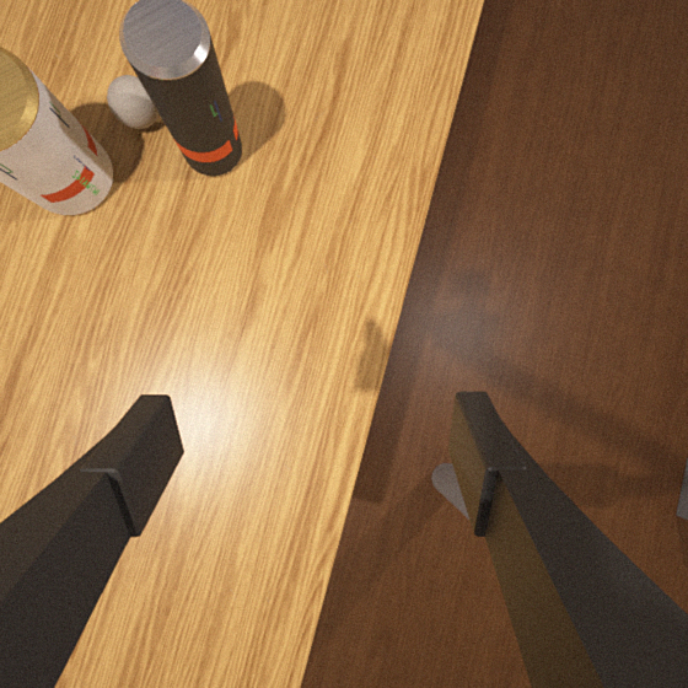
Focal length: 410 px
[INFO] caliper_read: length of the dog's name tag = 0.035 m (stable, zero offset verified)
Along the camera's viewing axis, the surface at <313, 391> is 0.371 m out.
